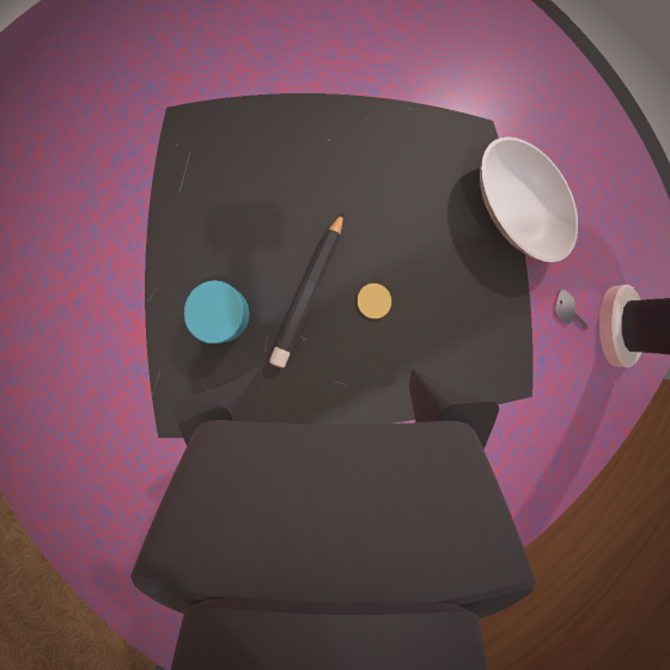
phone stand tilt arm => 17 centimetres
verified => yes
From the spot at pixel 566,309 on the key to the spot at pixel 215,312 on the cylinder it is 28.3 centimetres.
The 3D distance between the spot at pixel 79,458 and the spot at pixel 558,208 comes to 45.9 centimetres.
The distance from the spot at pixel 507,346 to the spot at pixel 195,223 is 24.8 centimetres.
